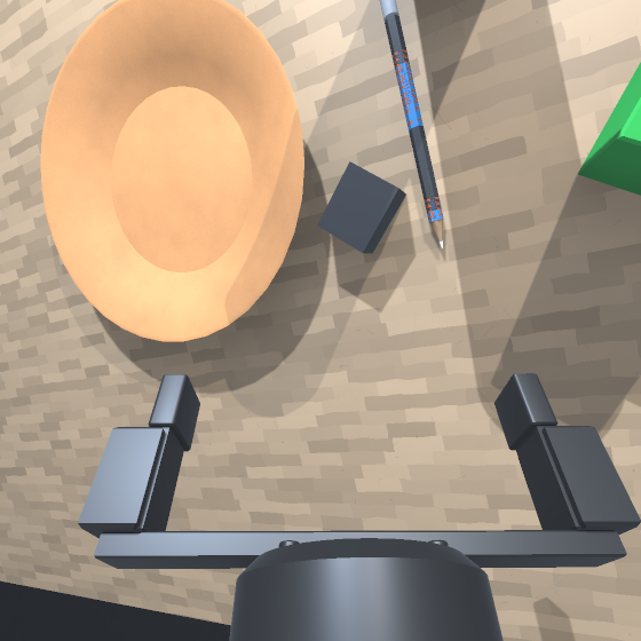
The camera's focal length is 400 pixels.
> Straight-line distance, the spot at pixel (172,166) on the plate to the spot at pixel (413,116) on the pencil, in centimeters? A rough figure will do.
16
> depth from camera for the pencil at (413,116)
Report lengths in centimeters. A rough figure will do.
20
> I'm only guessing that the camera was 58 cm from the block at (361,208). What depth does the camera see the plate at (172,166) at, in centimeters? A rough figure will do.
27
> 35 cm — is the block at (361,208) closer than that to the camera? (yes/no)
yes
